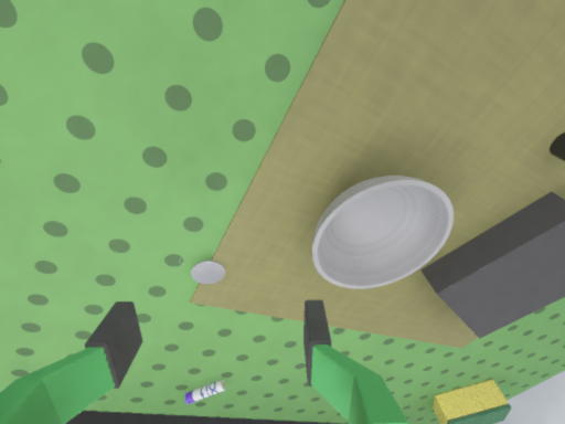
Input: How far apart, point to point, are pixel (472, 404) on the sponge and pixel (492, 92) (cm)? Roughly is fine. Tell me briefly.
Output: 45 centimetres
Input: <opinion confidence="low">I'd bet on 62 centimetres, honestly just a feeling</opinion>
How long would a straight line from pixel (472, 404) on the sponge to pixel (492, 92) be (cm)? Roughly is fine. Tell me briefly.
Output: Around 45 centimetres, point to point.
